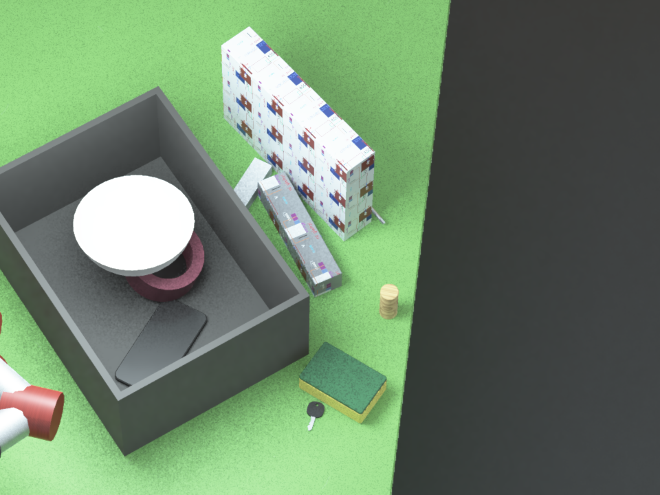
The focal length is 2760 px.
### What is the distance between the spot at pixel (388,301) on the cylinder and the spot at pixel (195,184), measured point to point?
1.1 feet

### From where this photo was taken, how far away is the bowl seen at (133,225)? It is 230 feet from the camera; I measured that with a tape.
That 230 feet doesn't fit this picture. I'd estimate 12.8 feet.

